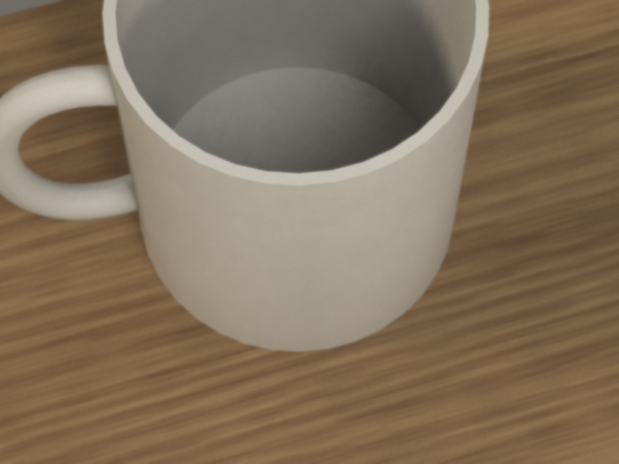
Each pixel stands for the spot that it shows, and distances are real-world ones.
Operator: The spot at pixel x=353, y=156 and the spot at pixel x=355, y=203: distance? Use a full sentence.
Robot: The segment joining the spot at pixel x=353, y=156 and the spot at pixel x=355, y=203 has a length of 10.7 centimeters.
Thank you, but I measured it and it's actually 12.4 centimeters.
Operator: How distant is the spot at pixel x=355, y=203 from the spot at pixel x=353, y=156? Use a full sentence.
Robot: As the crow flies, the spot at pixel x=353, y=156 to the spot at pixel x=355, y=203 is 12.4 centimeters.
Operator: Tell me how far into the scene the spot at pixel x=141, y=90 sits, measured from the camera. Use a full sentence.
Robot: Along the camera's viewing axis, the spot at pixel x=141, y=90 is 57.7 centimeters out.
